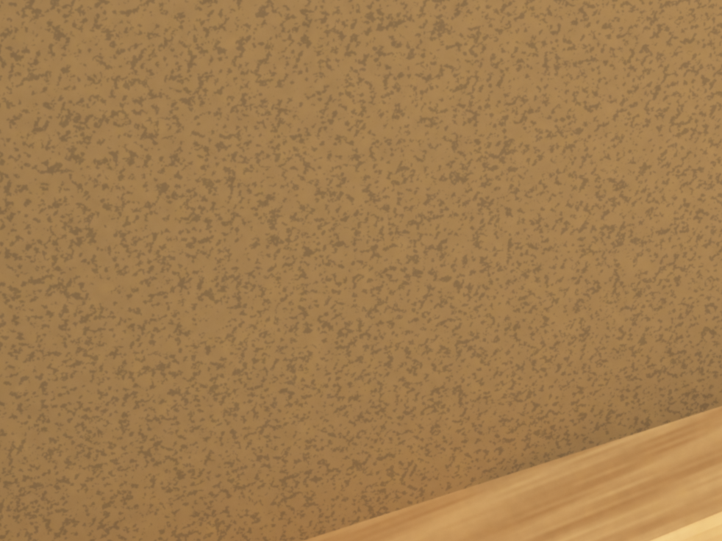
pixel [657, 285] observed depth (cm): 41.4
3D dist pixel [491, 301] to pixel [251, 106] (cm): 8.5
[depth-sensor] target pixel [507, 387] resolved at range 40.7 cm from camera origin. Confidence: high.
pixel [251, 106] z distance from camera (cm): 34.2
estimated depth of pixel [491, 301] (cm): 39.1
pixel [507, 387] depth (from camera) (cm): 40.7
